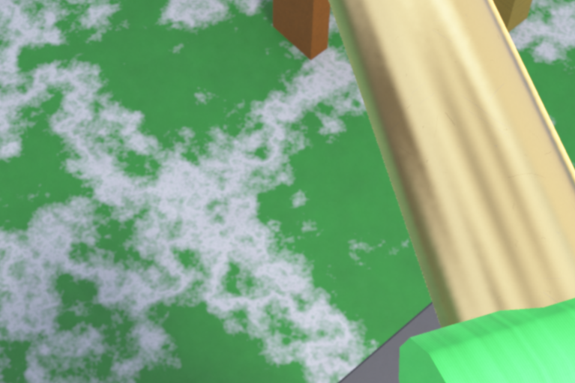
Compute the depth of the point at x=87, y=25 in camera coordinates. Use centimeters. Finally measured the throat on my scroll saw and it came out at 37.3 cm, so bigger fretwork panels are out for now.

211.5 cm.

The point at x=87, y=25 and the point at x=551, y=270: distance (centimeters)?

186.7 cm.

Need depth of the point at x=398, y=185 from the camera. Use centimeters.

37.5 cm.

